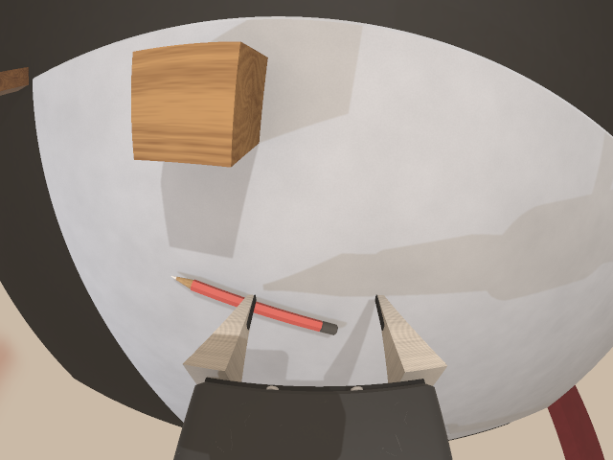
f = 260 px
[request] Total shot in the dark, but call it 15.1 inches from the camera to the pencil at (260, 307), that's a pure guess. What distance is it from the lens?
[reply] Around 6.4 inches
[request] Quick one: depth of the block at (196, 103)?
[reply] Around 2.8 inches
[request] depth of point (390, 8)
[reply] Around 24 inches
